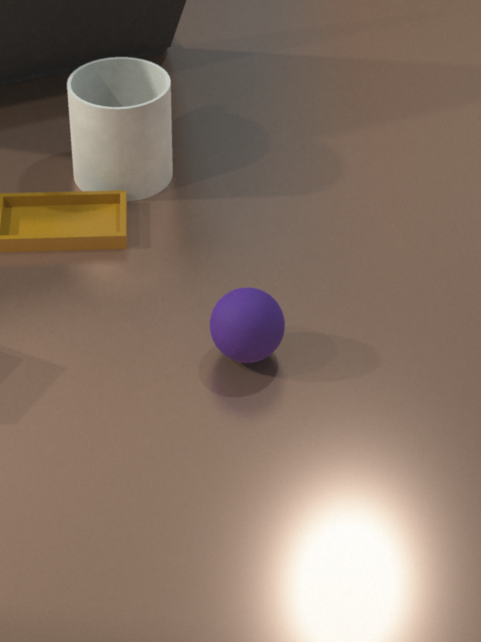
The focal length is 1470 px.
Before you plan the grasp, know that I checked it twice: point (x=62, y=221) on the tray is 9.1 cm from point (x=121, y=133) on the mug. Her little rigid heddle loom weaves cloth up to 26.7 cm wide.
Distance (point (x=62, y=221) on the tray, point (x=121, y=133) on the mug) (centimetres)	9.1
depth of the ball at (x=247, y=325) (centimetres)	108.6
